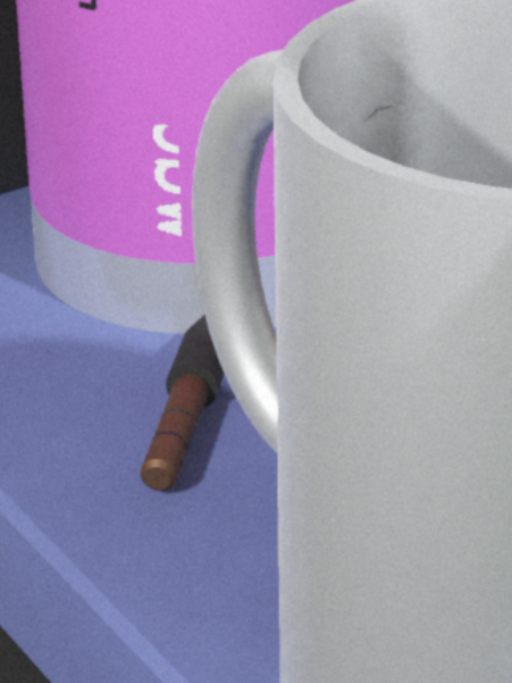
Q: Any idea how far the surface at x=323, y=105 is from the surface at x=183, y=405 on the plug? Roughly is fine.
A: 10 cm
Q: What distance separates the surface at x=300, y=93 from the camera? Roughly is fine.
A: 31 cm
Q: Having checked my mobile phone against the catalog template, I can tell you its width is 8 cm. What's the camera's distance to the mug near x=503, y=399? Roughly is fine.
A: 29 cm
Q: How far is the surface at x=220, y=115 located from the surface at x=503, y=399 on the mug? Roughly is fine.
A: 9 cm
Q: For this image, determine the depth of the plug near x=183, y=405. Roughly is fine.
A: 42 cm
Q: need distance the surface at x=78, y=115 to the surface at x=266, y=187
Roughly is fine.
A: 4 cm
